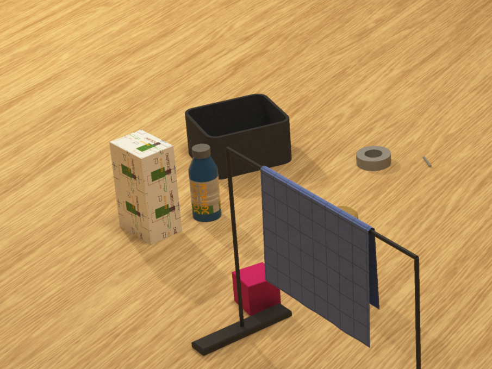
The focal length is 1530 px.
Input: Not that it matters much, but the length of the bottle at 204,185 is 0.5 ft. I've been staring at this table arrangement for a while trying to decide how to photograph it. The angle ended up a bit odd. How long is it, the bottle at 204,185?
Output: 0.5 ft
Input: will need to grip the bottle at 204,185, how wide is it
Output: Roughly 0.2 ft
